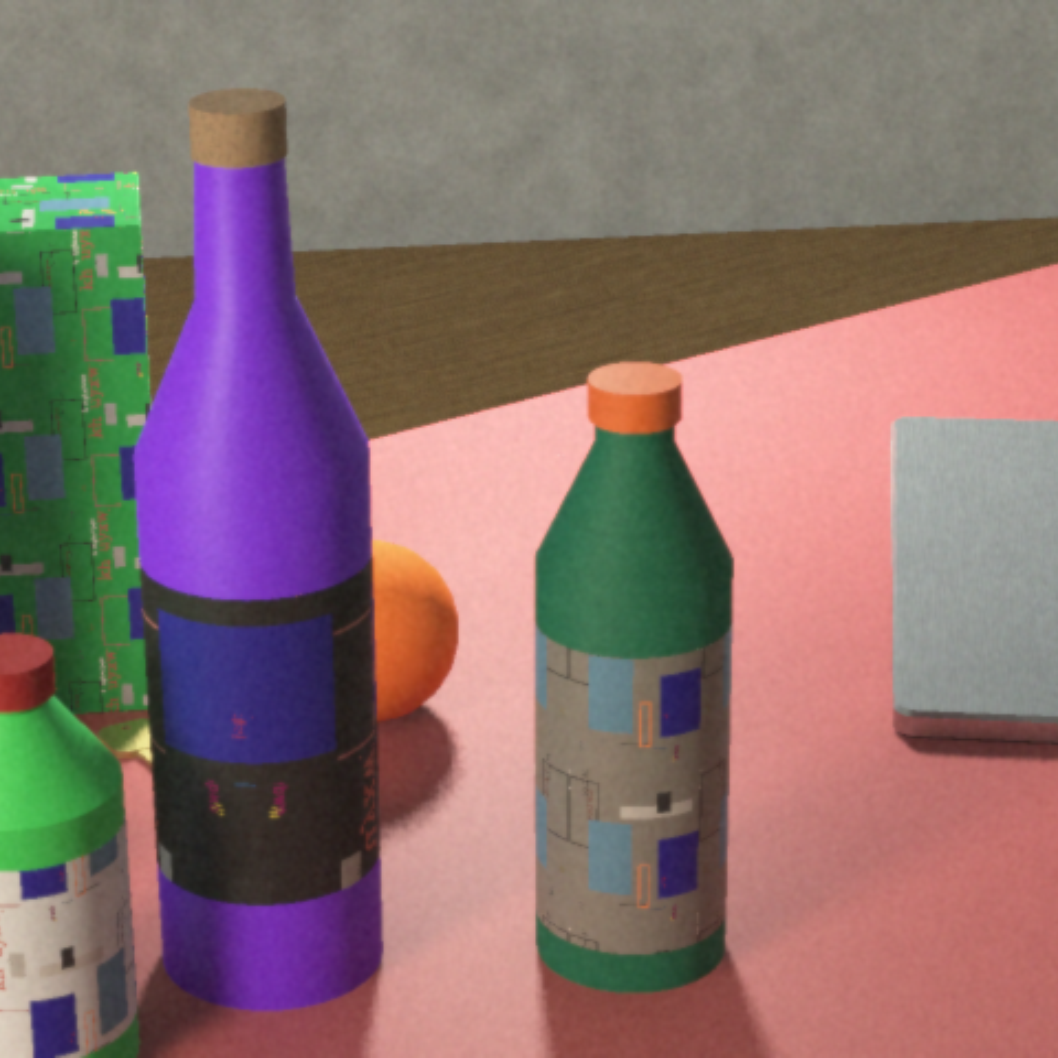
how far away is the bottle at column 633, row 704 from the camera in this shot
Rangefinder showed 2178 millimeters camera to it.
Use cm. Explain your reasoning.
Distance ≈ 217.8 cm (given)
Answer: 217.8 cm
